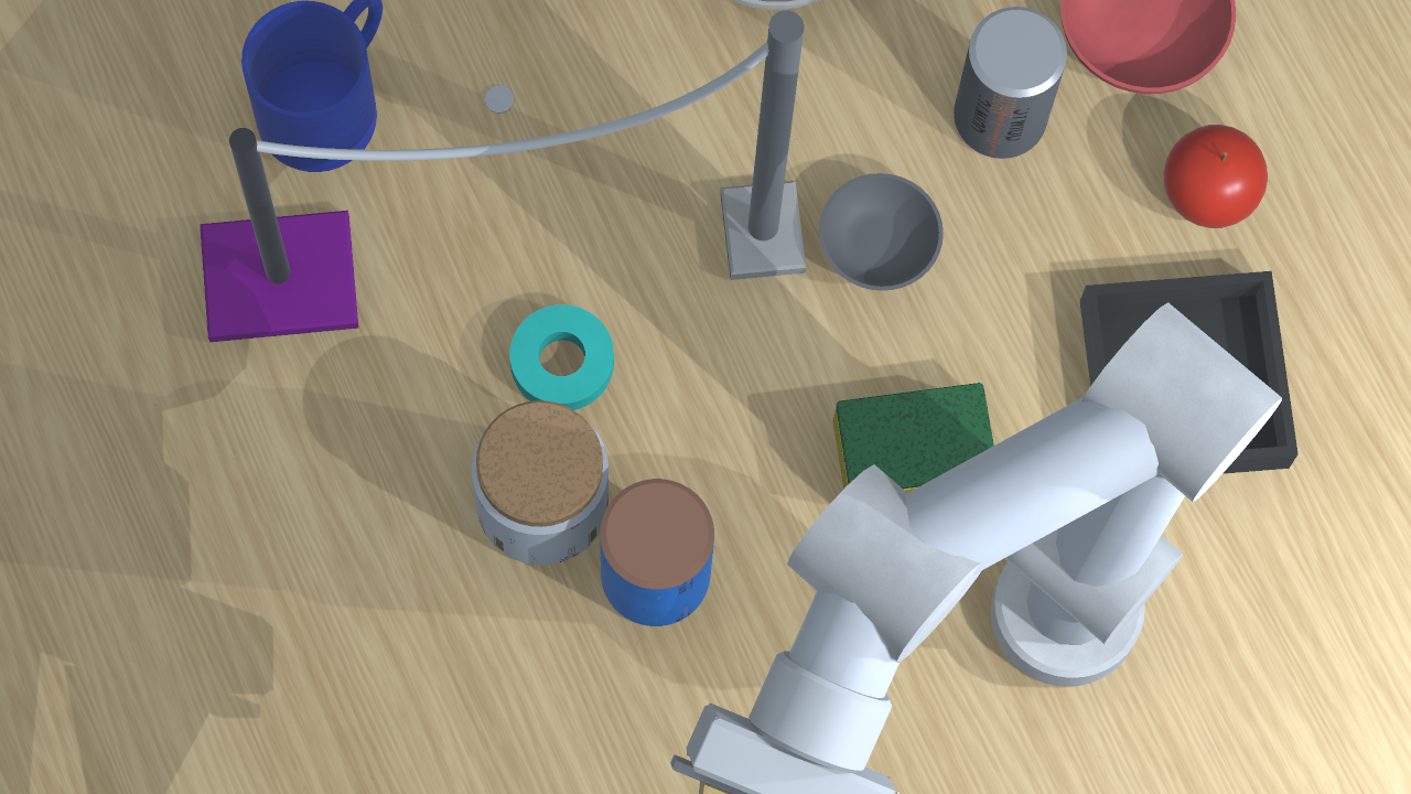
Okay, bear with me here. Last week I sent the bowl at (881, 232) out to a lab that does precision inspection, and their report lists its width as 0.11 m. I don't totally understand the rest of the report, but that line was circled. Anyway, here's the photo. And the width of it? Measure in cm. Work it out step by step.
Real size = 11.0 cm (given)
Answer: 11.0 cm
